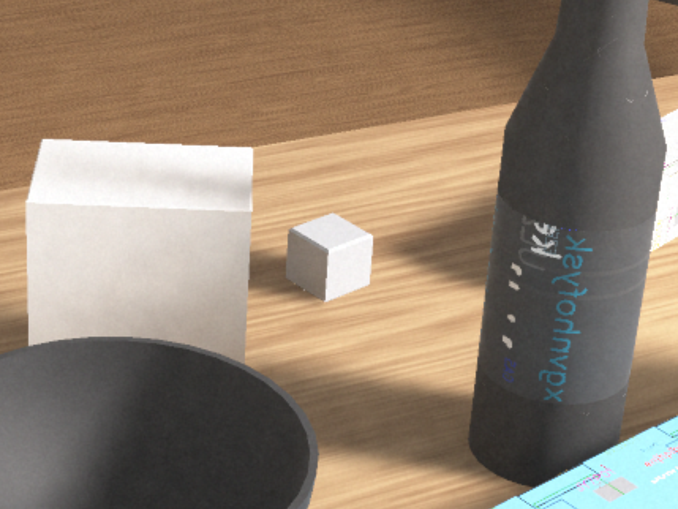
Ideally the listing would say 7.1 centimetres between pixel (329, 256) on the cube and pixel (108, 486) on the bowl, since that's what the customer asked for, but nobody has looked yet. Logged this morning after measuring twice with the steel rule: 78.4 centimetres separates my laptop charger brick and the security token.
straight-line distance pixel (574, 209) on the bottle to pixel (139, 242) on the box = 16.9 centimetres
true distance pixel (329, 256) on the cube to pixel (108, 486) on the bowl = 18.1 centimetres
